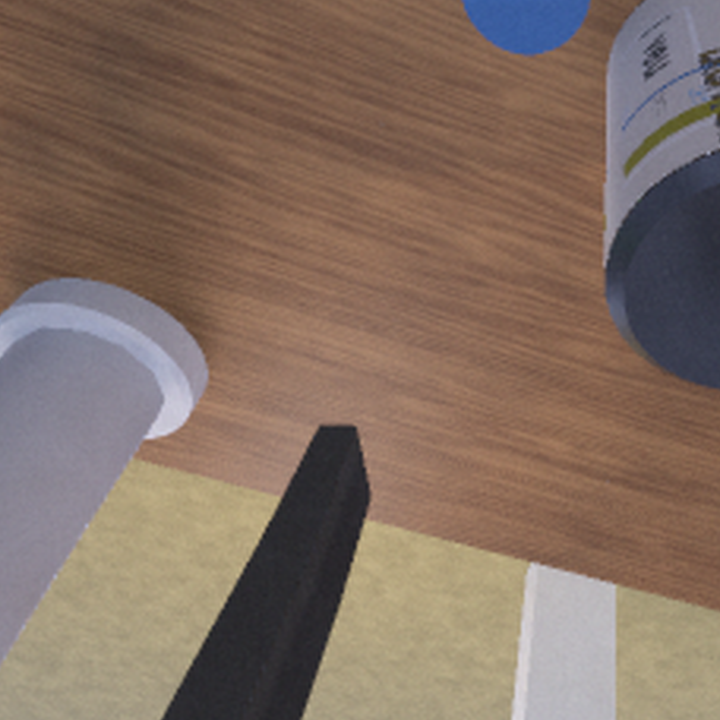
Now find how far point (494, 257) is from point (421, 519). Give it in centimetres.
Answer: Approximately 20.1 centimetres.
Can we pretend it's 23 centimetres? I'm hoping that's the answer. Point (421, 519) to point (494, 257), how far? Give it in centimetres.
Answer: Approximately 20.1 centimetres.
